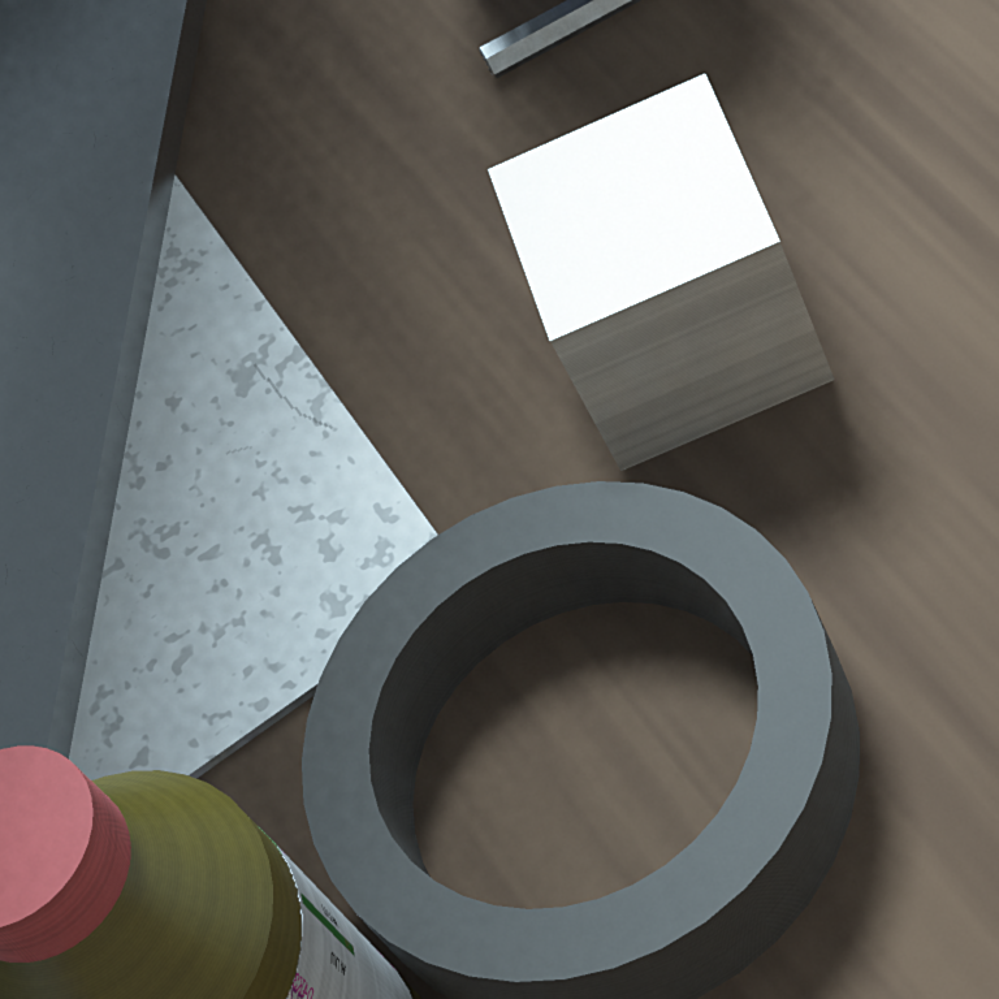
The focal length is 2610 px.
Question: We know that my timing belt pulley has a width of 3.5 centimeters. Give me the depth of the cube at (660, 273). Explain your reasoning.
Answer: Actual size: about 4.8 cm
Opposite edges: (545, 325), (772, 225)
Size in the image = sqrt((772 - 545)^2 + (325 - 225)^2) = 248 px
Distance = focal length * actual size / size in the image = 2610 * 4.8 / 248 = 50.5 cm
